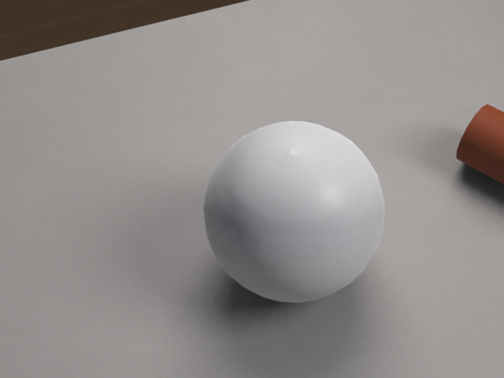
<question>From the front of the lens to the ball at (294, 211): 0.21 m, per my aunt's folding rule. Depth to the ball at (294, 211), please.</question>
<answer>0.21 m</answer>
